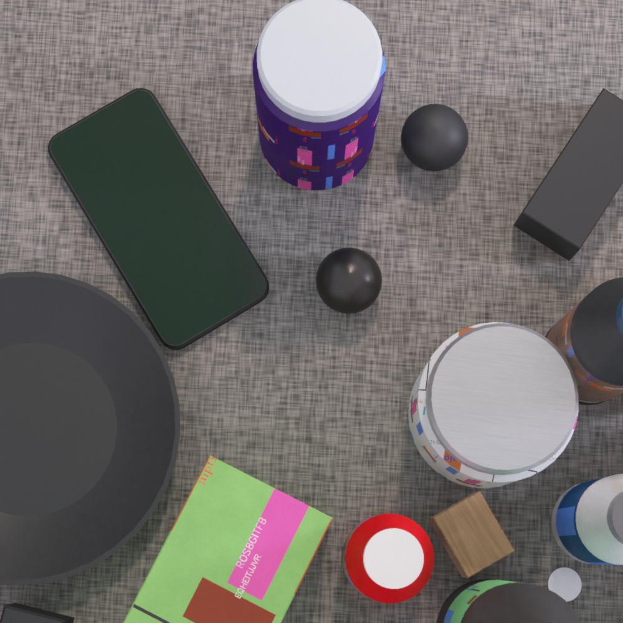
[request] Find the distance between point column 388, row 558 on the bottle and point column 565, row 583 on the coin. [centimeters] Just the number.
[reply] 15.4
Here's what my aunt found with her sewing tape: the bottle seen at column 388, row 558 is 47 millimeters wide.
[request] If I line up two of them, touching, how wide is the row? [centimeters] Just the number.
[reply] 9.4
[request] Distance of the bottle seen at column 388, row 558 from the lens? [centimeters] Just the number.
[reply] 73
